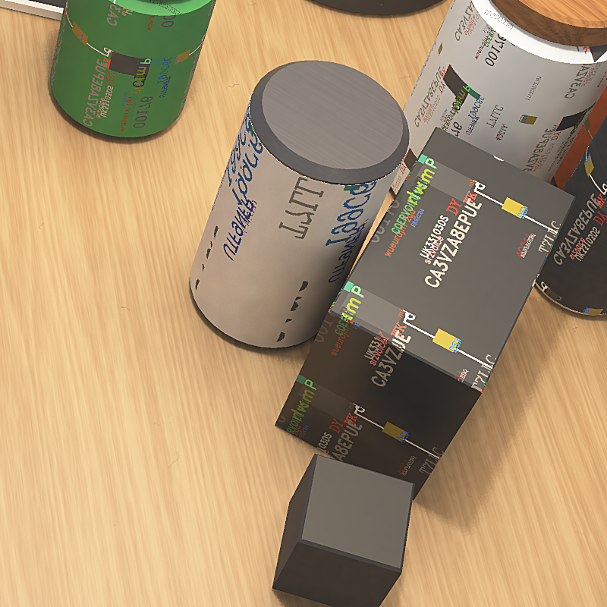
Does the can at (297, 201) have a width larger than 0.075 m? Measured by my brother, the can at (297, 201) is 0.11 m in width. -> yes
